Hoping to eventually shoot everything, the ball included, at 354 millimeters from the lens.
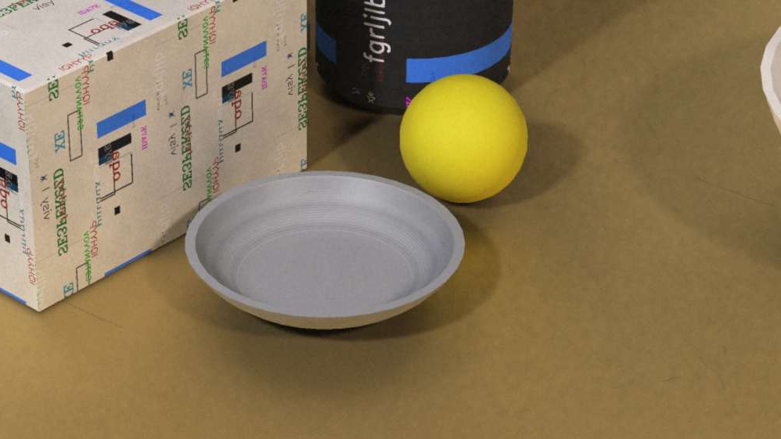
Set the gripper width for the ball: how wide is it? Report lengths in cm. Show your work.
Distance ≈ 80.8 cm
Opposite edges: (400, 138), (527, 138)
Span in pixels = 527 - 400 = 127 px
Focal length ≈ 2630 px
Real span = distance * span in pixels / focal length = 80.8 * 127 / 2630 = 3.9 cm
